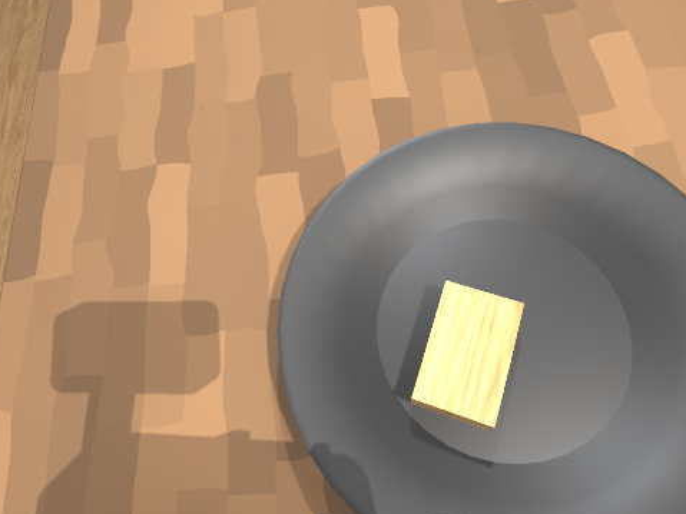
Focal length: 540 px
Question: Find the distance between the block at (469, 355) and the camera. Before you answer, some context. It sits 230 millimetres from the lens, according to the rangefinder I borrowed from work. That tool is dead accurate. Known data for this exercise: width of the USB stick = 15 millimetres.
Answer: 230 millimetres.

